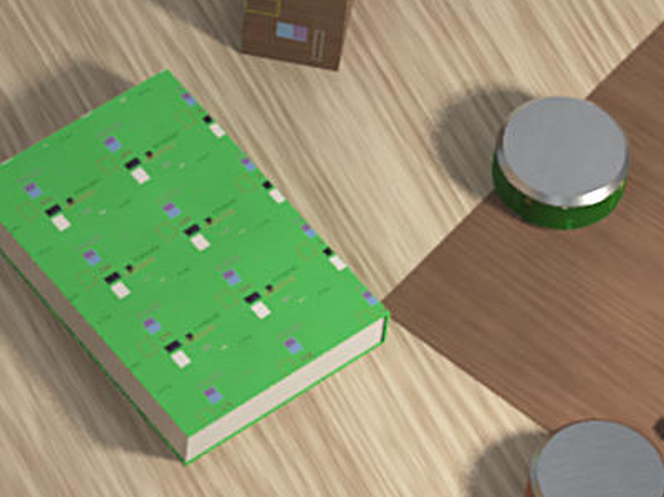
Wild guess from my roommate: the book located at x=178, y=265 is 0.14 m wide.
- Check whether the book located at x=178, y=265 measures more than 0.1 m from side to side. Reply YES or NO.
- YES
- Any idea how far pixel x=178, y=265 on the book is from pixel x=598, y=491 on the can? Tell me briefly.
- My estimate is 0.29 m.
